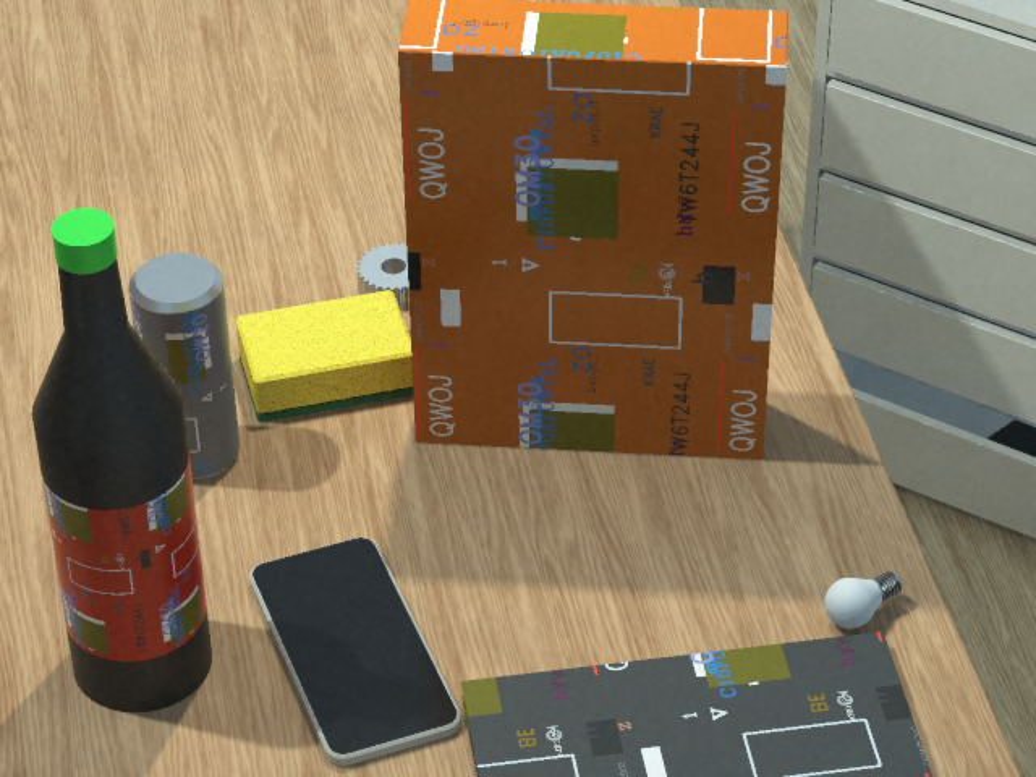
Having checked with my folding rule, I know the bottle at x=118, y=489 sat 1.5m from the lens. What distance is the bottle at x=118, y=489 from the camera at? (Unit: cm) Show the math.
Distance from the camera ~ 150.0 cm, as given
Answer: 150.0 cm
